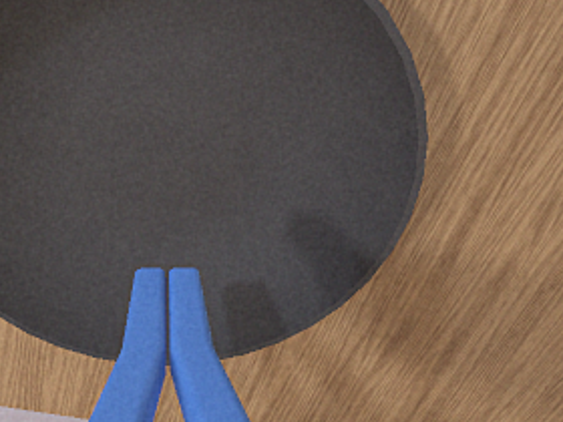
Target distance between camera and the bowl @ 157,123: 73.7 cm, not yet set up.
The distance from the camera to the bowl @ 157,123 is 21.5 cm.
